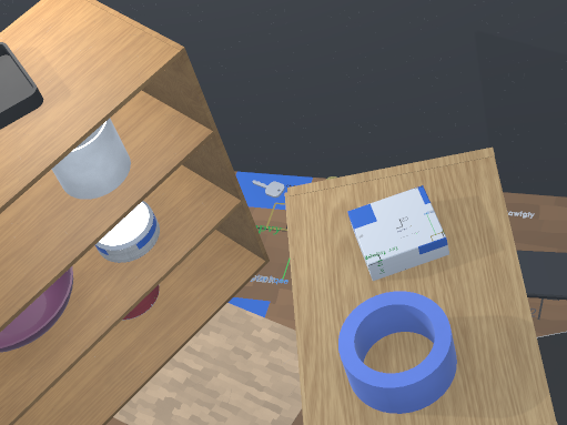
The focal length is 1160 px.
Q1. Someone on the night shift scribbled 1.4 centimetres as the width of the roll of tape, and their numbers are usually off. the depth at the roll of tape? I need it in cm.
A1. about 112.8 cm

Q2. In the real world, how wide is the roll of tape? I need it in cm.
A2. about 10.3 cm

